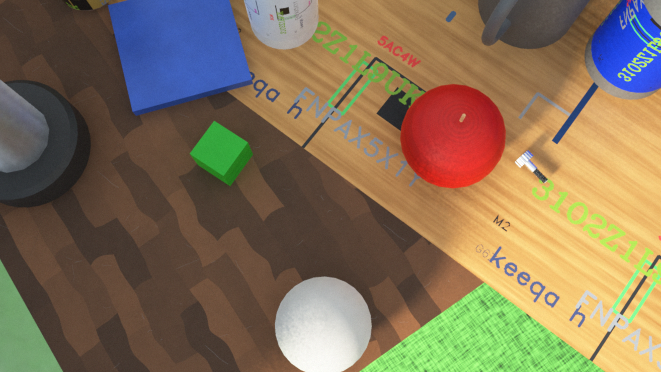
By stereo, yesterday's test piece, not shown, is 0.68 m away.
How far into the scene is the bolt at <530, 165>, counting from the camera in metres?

Roughly 0.506 m.

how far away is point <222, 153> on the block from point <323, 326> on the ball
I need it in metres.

The distance is about 0.152 m.

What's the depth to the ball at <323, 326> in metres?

0.423 m, roughly.

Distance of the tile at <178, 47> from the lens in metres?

Approximately 0.534 m.

